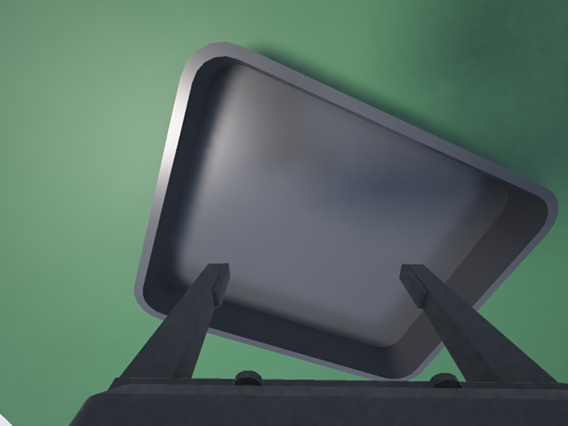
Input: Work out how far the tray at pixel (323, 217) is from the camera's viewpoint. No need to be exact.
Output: 18 centimetres
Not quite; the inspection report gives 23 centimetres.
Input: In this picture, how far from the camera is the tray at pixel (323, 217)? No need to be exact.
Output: 23 centimetres
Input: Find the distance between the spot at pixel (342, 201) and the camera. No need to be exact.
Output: 22 centimetres
